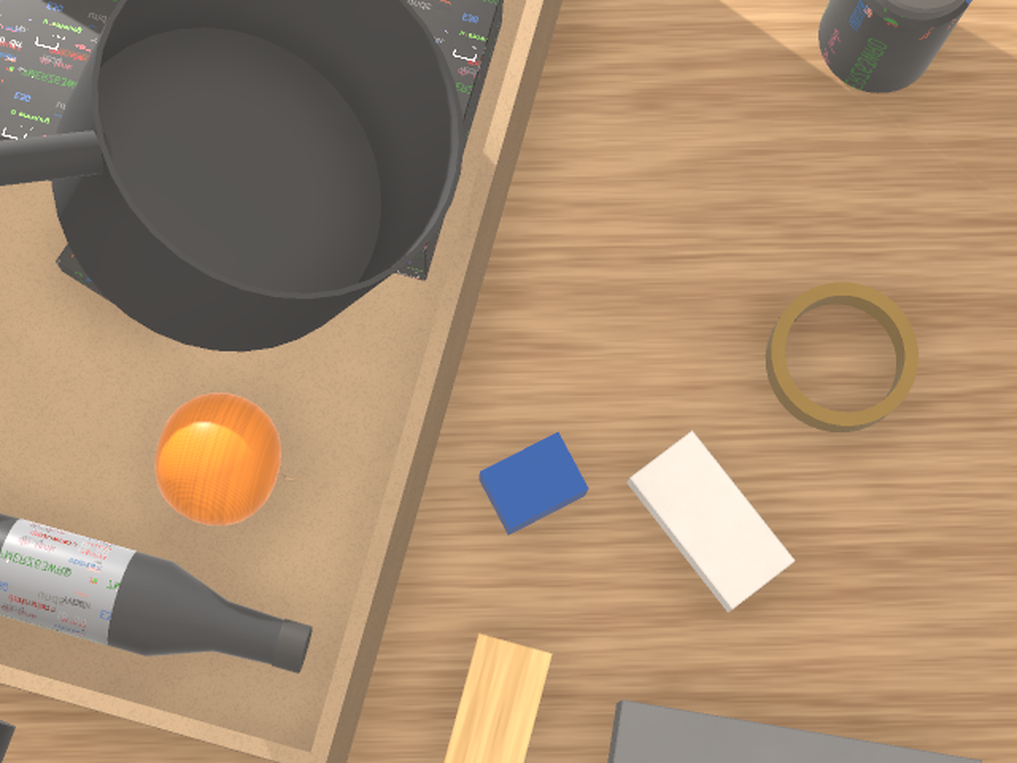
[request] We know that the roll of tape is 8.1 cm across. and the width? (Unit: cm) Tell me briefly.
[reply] 8.1 centimetres wide.
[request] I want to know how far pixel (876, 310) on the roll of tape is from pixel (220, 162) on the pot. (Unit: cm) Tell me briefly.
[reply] I get 36.4 centimetres.
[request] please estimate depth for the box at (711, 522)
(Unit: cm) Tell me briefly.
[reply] The camera is 106.9 centimetres from the box at (711, 522).
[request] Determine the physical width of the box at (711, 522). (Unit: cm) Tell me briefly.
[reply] 4.4 centimetres wide.
